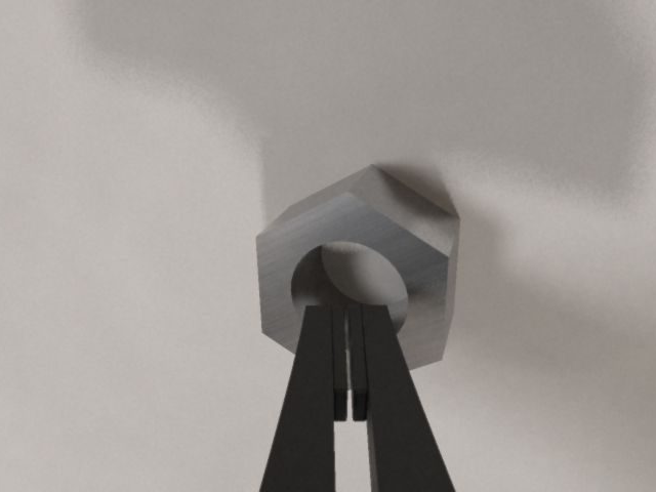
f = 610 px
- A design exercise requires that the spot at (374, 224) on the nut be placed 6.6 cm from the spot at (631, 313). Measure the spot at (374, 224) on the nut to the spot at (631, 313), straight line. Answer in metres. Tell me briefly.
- My estimate is 0.058 metres.
